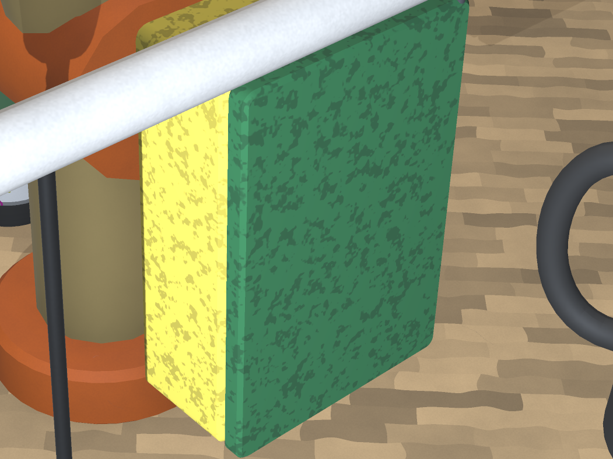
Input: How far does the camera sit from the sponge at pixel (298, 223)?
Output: Approximately 353 millimetres
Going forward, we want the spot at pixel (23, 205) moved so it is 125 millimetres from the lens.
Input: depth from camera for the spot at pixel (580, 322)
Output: Approximately 518 millimetres
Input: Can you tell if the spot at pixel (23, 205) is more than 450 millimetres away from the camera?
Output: Yes
